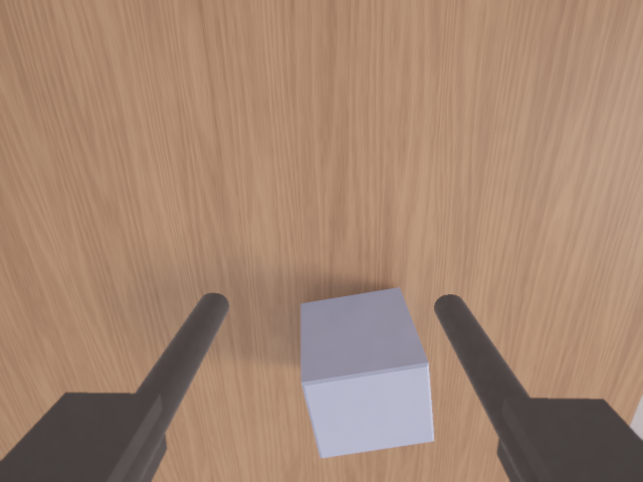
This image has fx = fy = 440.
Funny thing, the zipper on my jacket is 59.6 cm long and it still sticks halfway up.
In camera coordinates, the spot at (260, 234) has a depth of 23.3 cm.
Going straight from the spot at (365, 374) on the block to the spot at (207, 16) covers 17 cm.
